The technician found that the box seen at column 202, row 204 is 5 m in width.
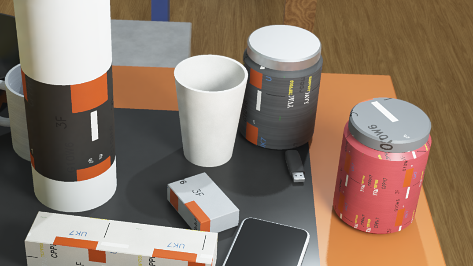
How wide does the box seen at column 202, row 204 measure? 5 m can't be right. It looks like about 5 centimetres.
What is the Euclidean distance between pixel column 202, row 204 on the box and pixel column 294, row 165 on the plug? Straight line: 13.5 centimetres.
